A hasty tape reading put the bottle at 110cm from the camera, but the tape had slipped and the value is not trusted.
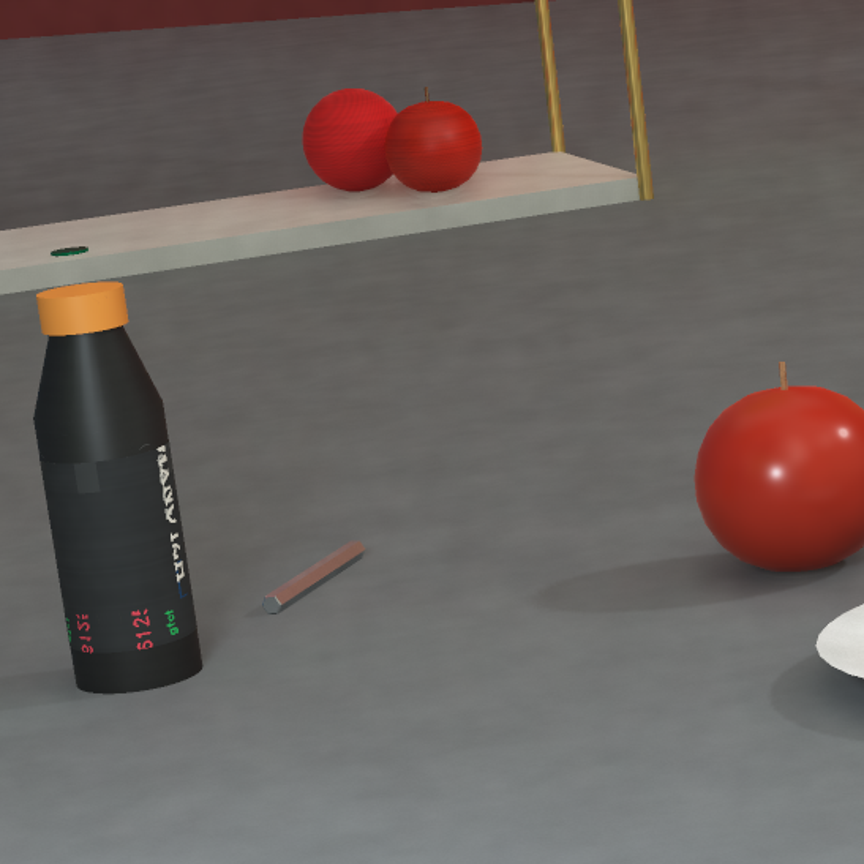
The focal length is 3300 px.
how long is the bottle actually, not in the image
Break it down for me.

Depth: about 114.3 cm
Edges: (77, 284), (142, 689)
Span in the image = sqrt((142 - 77)^2 + (689 - 284)^2) = 410 px
Physical span = depth * span in the image / focal length = 114.3 * 410 / 3300 = 14.2 cm
